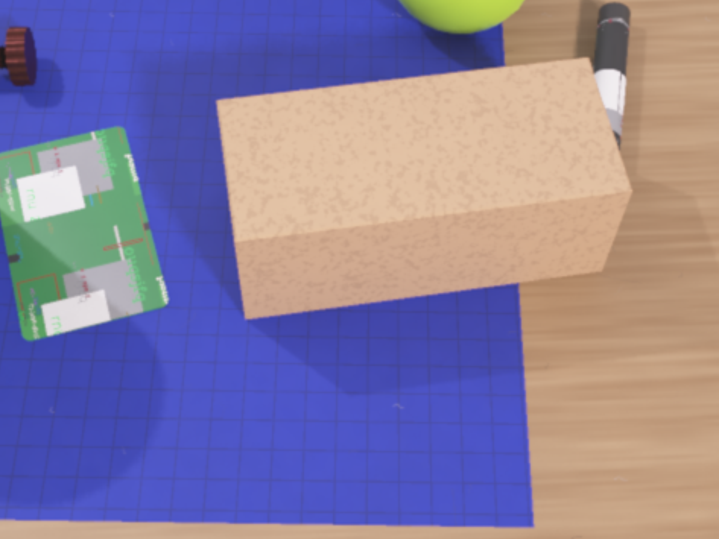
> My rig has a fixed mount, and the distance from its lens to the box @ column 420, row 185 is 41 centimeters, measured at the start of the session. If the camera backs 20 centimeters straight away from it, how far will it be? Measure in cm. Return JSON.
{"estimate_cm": 61}
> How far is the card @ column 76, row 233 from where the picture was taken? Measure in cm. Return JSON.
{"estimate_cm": 46.4}
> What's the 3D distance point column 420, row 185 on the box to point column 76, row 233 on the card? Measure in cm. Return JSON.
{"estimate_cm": 14}
